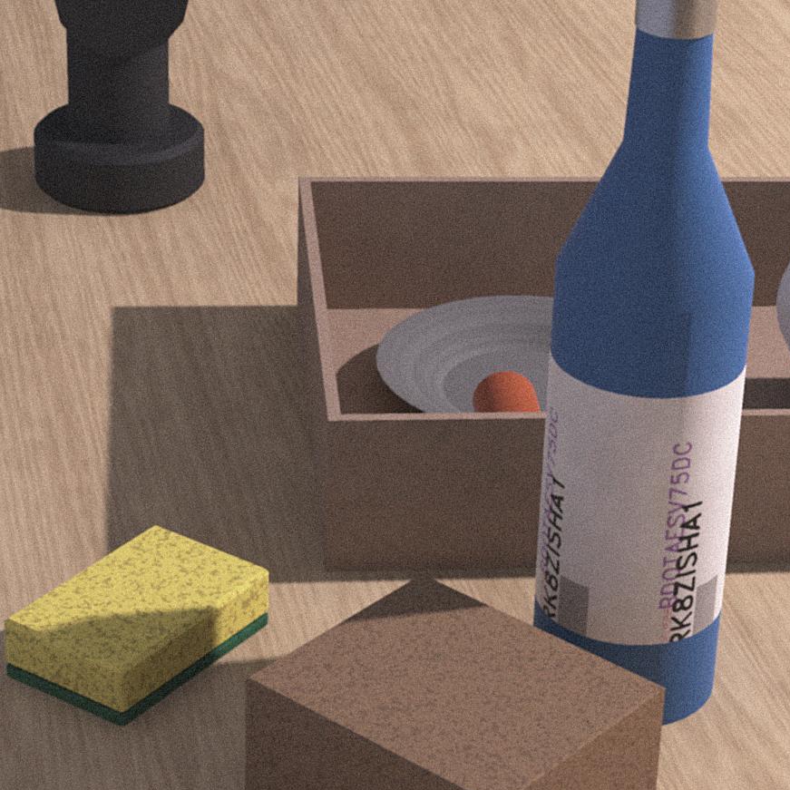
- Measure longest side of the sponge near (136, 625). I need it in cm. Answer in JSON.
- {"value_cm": 10.1}
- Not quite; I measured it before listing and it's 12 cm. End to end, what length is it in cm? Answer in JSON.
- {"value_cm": 12}
